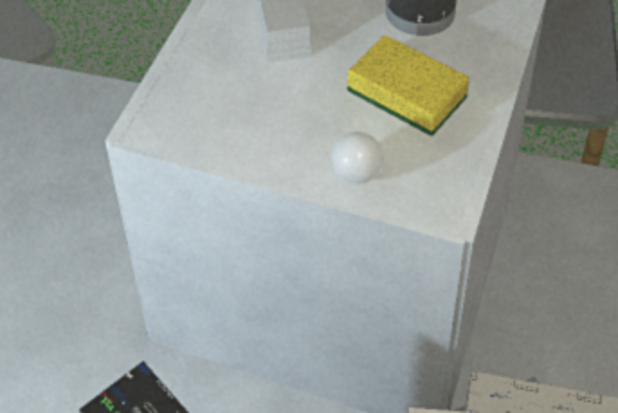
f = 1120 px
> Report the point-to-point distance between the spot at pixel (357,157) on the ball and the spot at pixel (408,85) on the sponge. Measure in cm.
9.4 cm.
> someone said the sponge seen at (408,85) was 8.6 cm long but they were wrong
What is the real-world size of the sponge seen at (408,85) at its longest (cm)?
8.9 cm.
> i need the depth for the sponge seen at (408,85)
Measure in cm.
90.5 cm.
